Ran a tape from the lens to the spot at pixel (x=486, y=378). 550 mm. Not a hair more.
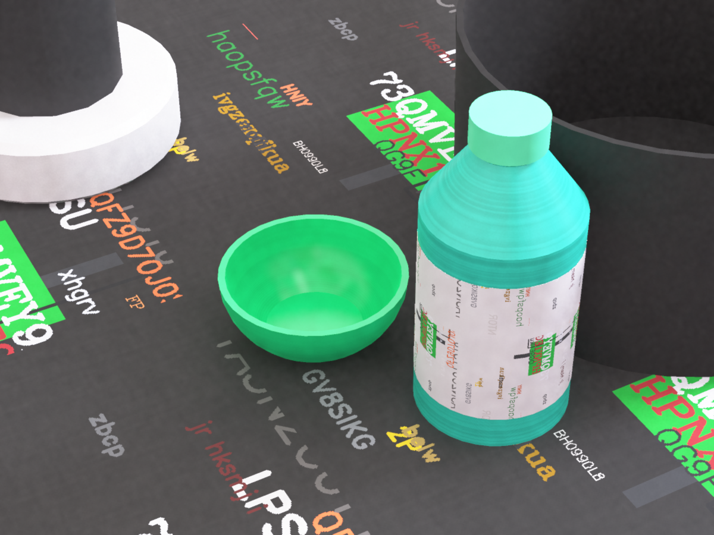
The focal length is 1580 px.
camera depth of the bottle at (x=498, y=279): 521 mm
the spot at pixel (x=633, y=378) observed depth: 598 mm
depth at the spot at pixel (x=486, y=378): 550 mm
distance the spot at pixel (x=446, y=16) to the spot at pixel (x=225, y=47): 115 mm
